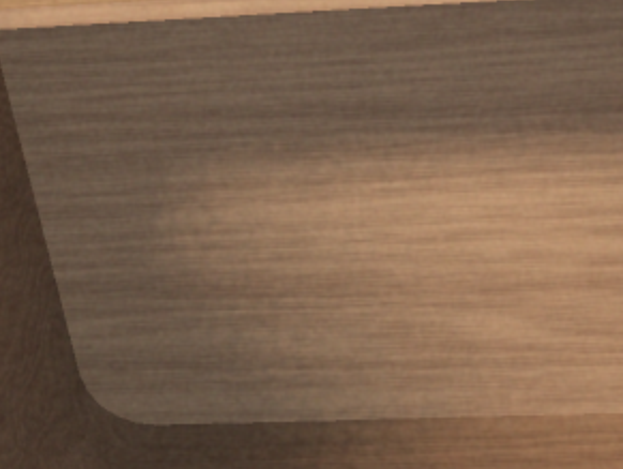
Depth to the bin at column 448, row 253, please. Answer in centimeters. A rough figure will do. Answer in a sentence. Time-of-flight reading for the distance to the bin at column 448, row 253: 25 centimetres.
That's 25 centimetres.

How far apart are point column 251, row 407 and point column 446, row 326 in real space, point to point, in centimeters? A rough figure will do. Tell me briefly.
Straight line: 7 centimetres.

